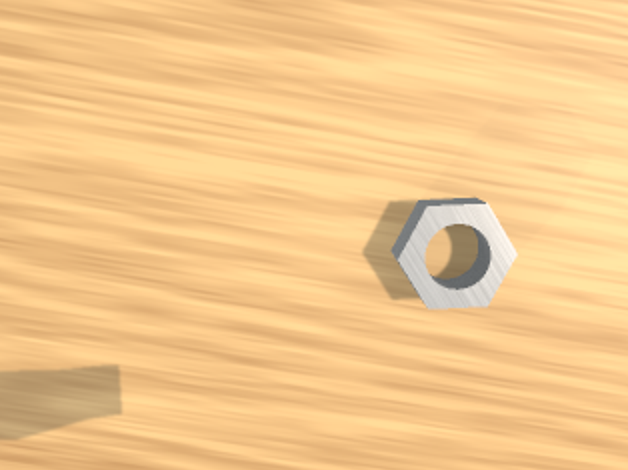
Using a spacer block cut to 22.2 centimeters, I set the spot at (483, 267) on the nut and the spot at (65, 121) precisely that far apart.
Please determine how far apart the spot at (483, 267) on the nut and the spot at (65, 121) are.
22.2 centimeters
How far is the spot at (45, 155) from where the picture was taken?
46.1 centimeters
